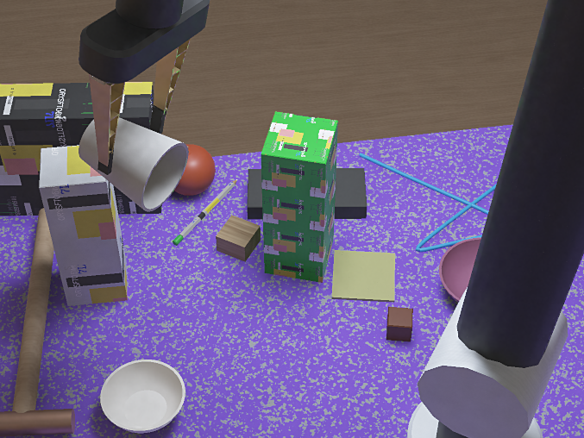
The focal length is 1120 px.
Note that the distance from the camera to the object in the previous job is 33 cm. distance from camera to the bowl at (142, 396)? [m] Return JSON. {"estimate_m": 1.24}
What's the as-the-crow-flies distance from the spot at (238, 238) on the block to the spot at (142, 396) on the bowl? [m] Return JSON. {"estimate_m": 0.24}
